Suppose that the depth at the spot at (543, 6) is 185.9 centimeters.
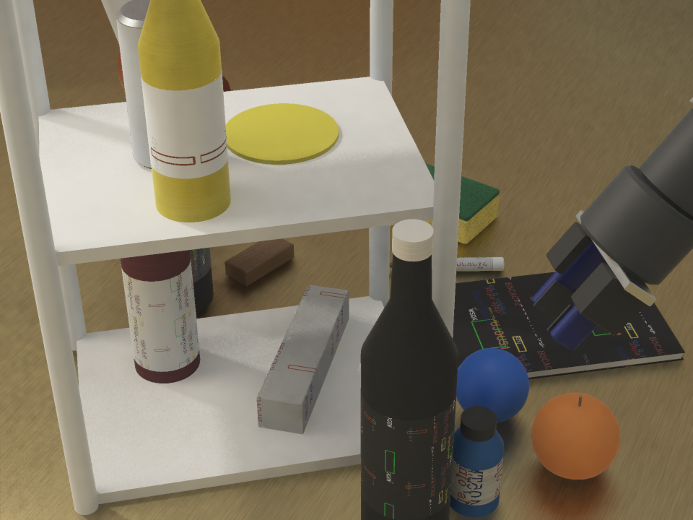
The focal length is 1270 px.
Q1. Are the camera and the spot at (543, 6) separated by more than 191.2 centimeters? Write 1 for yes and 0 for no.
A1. 0

